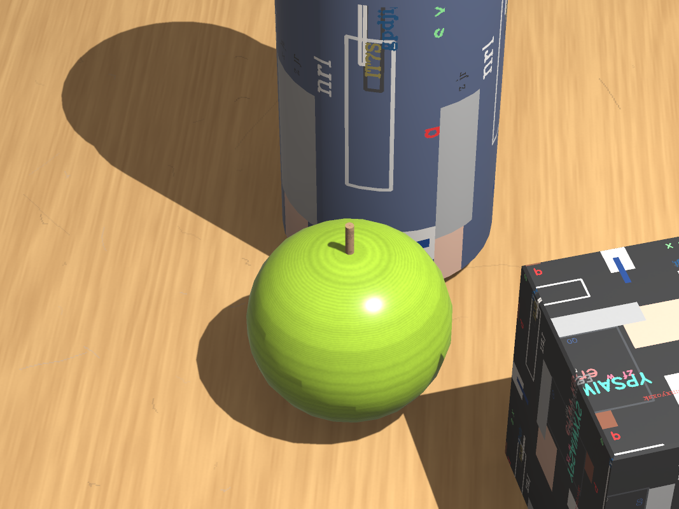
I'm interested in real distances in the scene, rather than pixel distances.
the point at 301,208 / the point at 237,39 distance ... 12.7 centimeters
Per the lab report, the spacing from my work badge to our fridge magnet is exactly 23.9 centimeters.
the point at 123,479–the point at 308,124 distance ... 11.6 centimeters
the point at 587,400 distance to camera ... 44.9 centimeters
